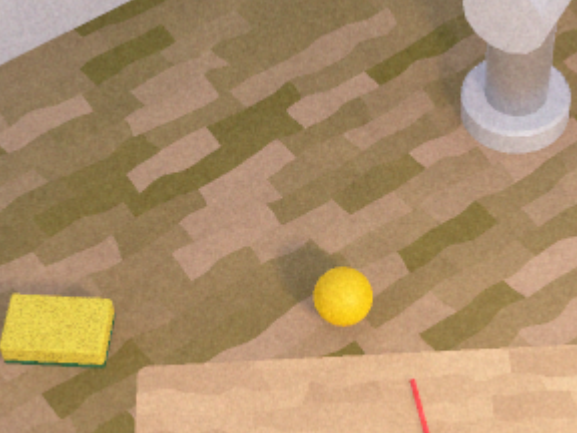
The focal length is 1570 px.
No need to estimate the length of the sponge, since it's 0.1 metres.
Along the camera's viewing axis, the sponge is 1.47 metres out.
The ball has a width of 0.05 metres.
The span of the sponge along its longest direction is 0.1 metres.
